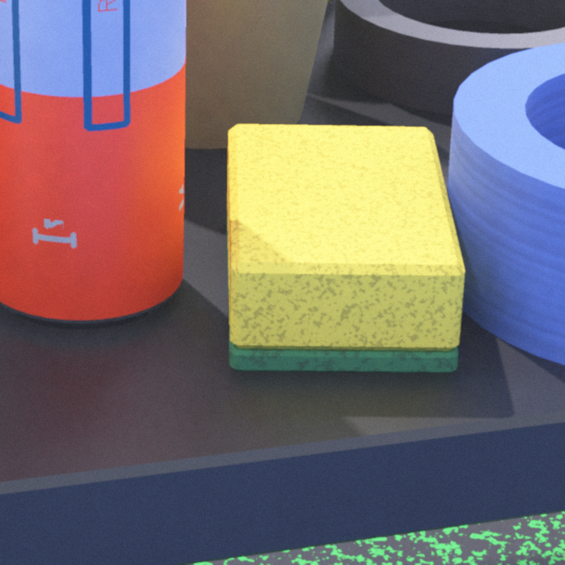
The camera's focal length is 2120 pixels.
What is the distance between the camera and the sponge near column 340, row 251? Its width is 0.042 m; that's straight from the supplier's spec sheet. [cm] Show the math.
Real size = 4.2 cm (as stated)
Opposite edges: (228, 247), (459, 250)
Apparent size = √((459 − 228)² + (250 − 247)²) = 231 px
Depth = focal length × real size ÷ apparent size = 2120 × 4.2 ÷ 231 = 38.5 cm
